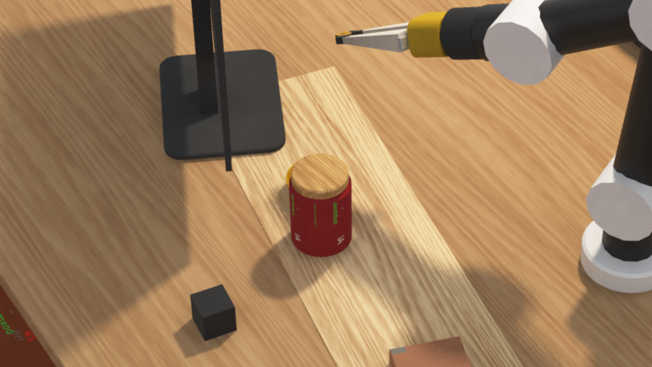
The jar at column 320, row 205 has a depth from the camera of 236 centimetres.
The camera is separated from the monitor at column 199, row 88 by 260 centimetres.
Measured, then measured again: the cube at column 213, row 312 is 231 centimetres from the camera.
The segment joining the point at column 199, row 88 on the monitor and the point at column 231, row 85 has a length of 9 centimetres.
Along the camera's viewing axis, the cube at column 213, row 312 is 231 centimetres out.
